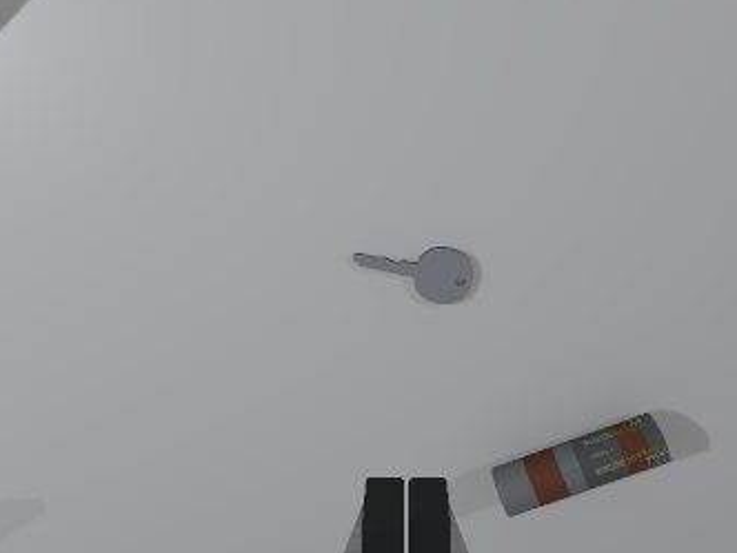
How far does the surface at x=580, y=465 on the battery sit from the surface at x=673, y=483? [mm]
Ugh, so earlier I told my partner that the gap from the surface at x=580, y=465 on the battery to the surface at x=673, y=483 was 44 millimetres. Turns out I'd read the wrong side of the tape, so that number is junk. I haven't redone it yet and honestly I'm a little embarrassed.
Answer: 56 millimetres
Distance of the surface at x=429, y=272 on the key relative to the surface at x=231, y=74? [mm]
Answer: 103 millimetres
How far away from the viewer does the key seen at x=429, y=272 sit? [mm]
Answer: 240 millimetres
